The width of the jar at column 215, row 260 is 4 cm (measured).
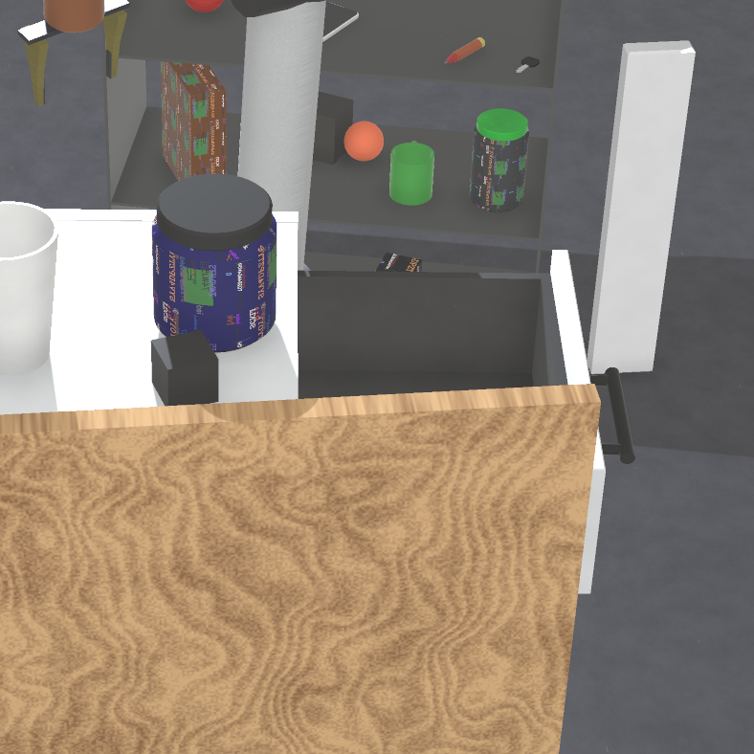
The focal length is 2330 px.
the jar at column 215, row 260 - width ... 4 cm.
